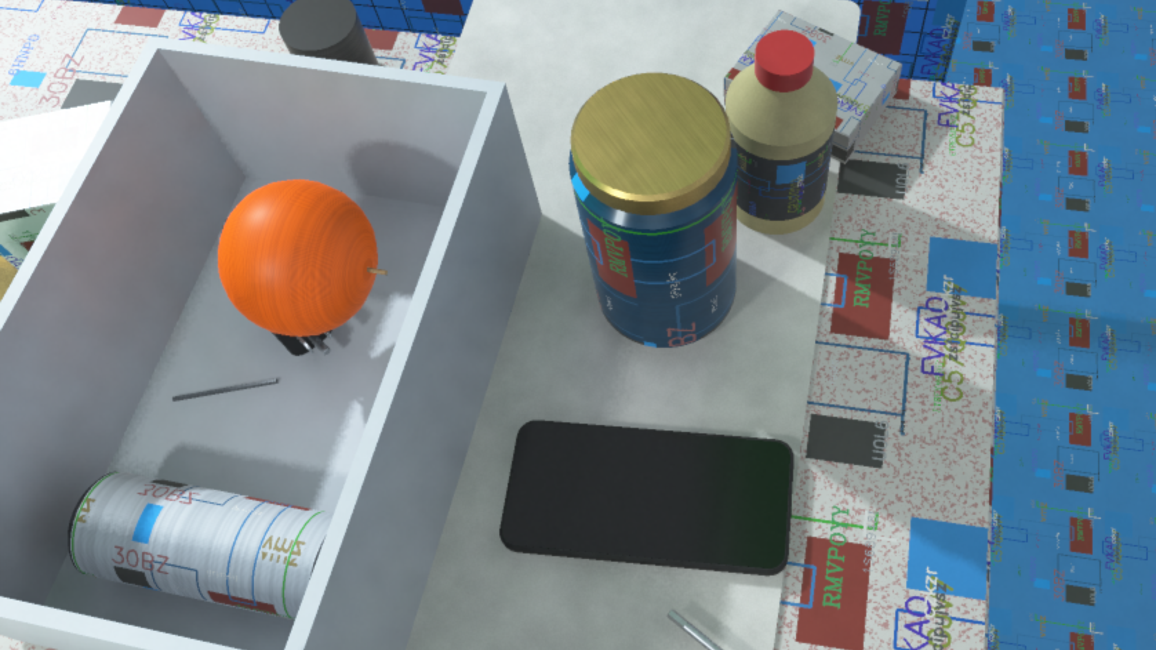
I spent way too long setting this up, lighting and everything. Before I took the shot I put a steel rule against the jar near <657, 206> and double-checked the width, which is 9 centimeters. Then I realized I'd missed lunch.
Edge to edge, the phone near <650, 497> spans 9 centimeters.
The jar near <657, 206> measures 9 centimeters across.
